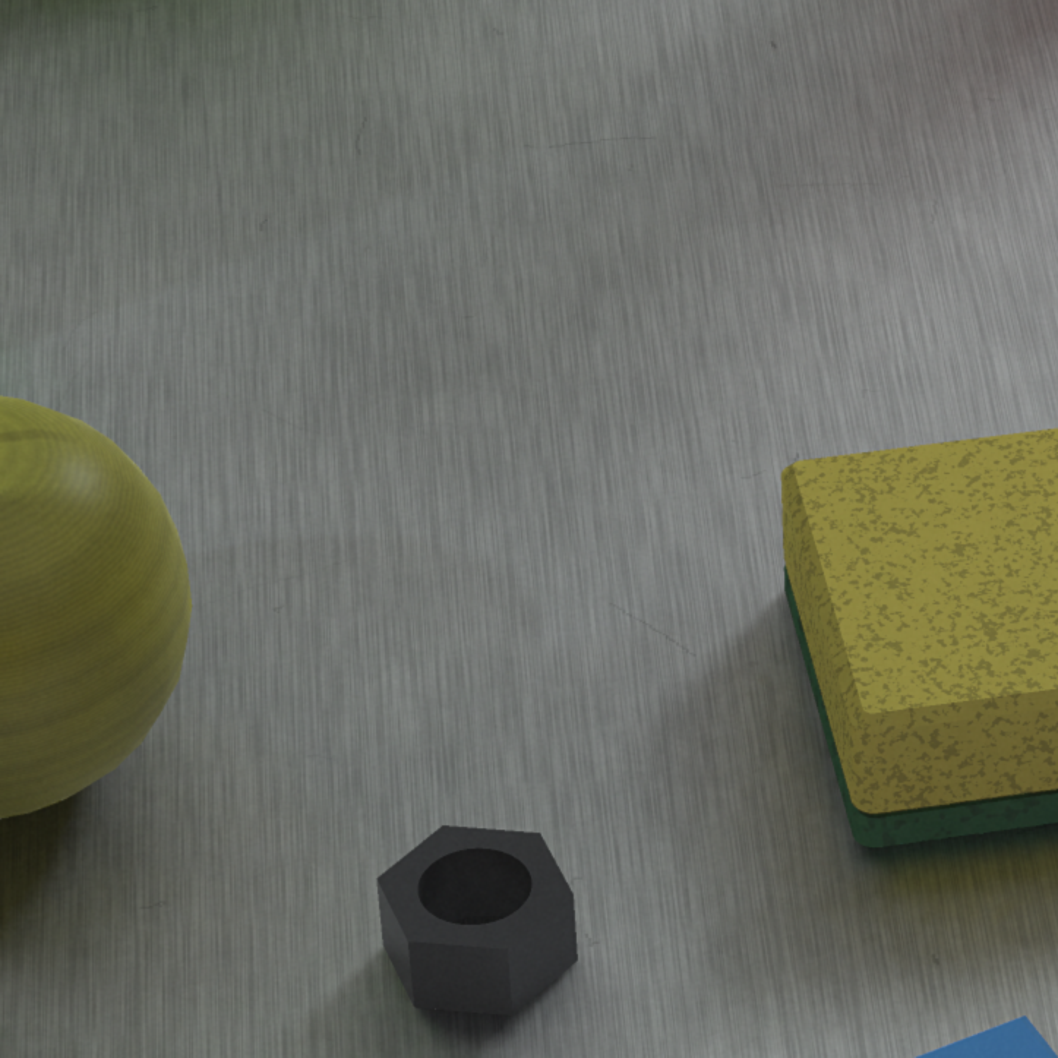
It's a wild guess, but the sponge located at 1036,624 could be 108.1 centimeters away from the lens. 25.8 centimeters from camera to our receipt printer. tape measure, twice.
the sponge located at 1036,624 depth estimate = 81.1 centimeters
